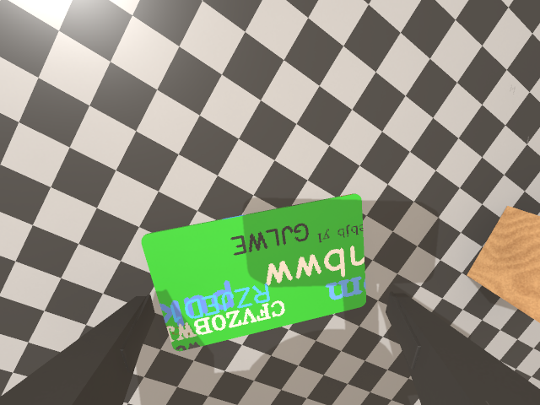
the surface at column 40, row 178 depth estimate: 100 mm
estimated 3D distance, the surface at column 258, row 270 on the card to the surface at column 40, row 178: 82 mm
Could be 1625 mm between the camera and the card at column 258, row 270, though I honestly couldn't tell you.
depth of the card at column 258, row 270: 123 mm
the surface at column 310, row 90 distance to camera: 107 mm
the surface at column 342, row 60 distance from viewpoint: 106 mm
